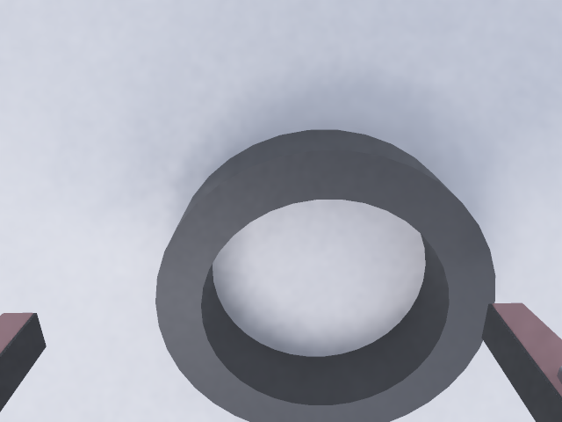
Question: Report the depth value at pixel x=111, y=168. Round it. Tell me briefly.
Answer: Maybe 14 cm.

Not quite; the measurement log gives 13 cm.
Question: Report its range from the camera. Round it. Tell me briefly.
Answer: 13 cm.

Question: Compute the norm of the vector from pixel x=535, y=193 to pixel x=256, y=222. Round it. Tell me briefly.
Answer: Straight line: 8 cm.

